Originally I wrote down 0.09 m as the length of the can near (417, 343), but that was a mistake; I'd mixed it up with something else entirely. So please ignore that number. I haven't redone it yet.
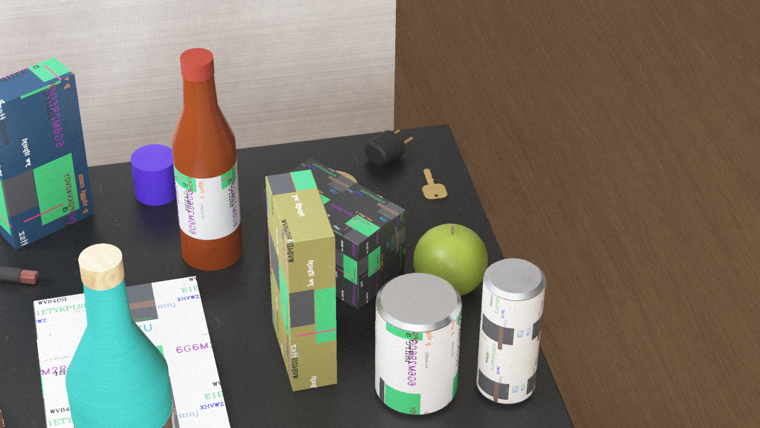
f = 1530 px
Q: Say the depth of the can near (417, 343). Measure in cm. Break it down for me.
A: True span ≈ 12.6 cm
Edges: (417, 414), (419, 273)
Apparent span = √((419 - 417)² + (414 - 273)²) = 141 px
Depth = focal length × true span / apparent span = 1530 × 12.6 / 141 = 136.7 cm
